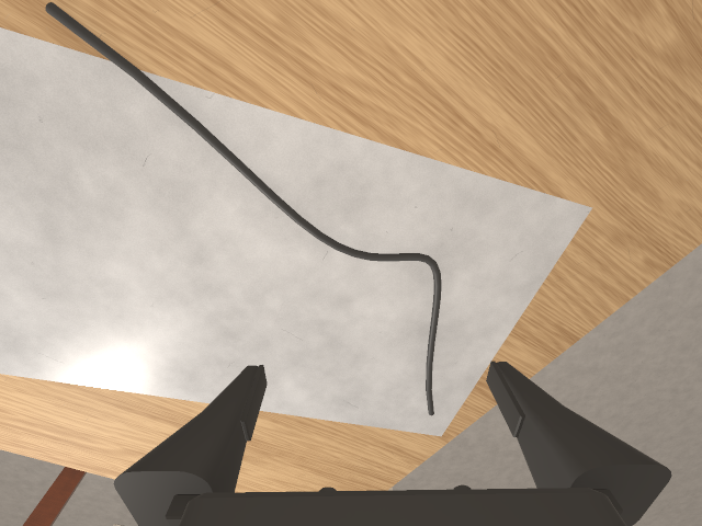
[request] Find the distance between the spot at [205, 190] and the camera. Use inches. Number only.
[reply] 8.6
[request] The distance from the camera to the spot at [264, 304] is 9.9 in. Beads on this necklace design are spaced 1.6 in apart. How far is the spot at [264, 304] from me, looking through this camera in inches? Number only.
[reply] 9.9
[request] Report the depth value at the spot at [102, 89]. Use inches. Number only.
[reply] 7
